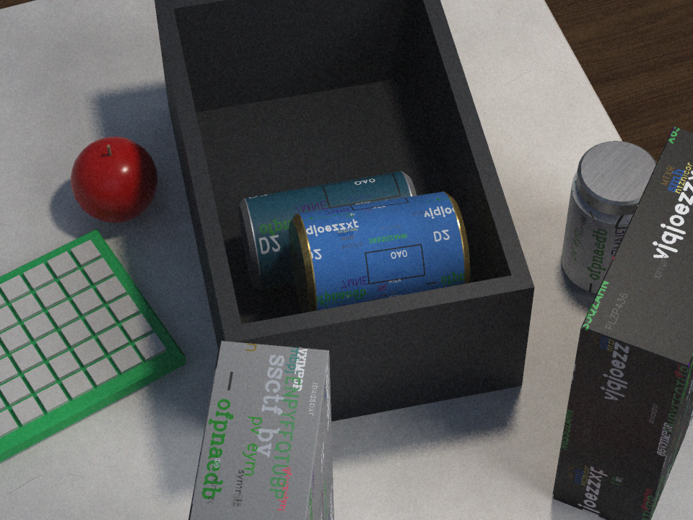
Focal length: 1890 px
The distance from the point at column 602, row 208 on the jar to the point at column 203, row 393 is 12 inches.
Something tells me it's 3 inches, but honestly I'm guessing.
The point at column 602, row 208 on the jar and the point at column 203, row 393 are 12 inches apart.
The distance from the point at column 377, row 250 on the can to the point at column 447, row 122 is 6 inches.
